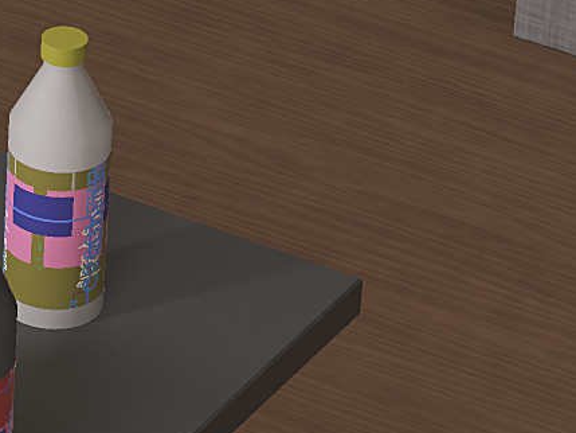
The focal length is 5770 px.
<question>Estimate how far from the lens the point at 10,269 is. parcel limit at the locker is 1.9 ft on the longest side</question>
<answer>12.4 ft</answer>
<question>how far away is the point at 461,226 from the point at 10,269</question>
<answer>5.4 ft</answer>
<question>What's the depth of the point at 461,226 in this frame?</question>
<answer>17.6 ft</answer>
